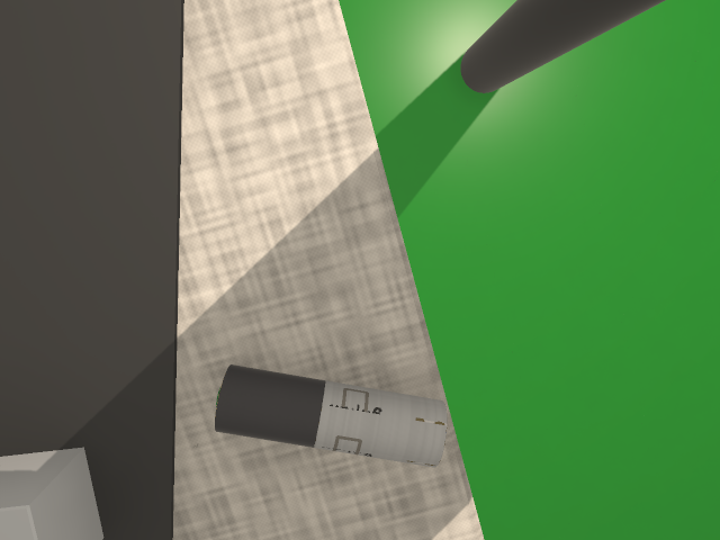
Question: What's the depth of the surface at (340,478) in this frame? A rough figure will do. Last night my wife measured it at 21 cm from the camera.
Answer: No need to estimate: it's 21 cm.

